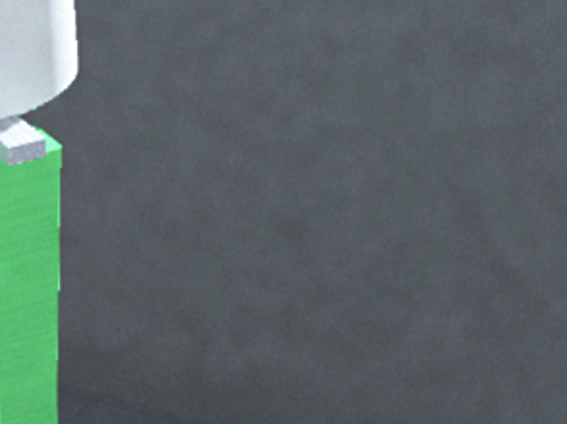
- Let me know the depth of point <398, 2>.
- 41.6 inches
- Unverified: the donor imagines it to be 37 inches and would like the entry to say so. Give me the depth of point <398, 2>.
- 41.6 inches
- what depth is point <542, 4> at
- 40.3 inches
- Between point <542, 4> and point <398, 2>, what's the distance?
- 2.3 inches
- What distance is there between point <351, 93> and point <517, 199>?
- 2.9 inches
